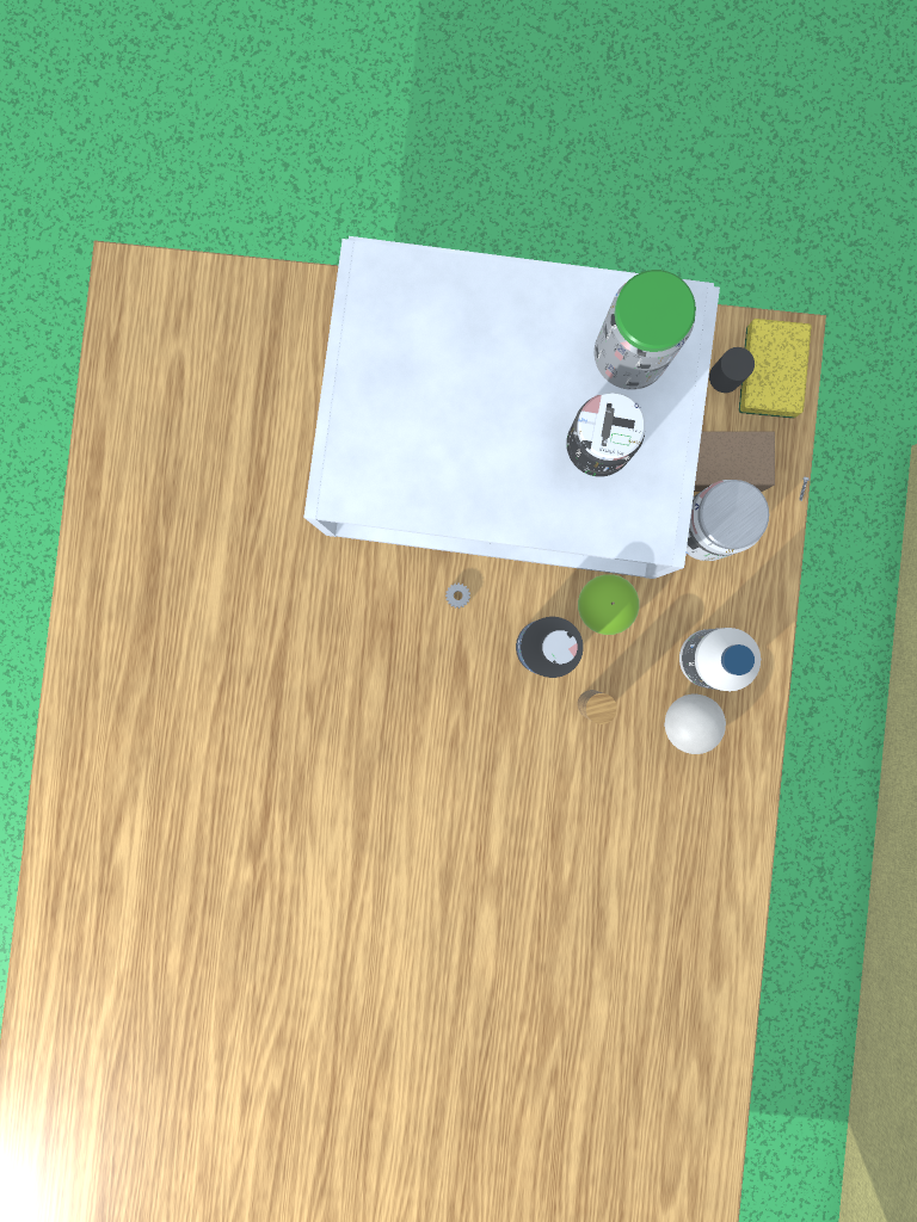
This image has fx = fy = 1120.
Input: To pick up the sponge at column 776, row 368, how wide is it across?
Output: 0.057 metres
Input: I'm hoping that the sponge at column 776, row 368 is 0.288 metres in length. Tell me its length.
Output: 0.103 metres
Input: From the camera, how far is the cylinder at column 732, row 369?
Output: 1.184 metres
